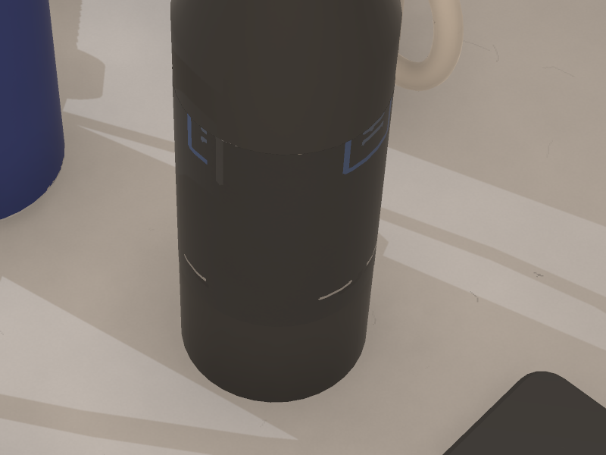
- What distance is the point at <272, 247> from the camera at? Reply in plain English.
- Measured from the camera, the point at <272, 247> is 17.9 in away.
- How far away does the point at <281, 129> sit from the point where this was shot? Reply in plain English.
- Measured from the camera, the point at <281, 129> is 16.4 in away.
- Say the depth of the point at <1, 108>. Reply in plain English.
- The distance between the lens and the point at <1, 108> is 20.2 in.
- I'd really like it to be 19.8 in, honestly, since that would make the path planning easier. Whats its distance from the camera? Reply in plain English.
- The z-distance from the camera to the point at <1, 108> is 20.2 in.
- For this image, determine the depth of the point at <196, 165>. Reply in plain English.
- The point at <196, 165> is at a depth of 17.4 in.
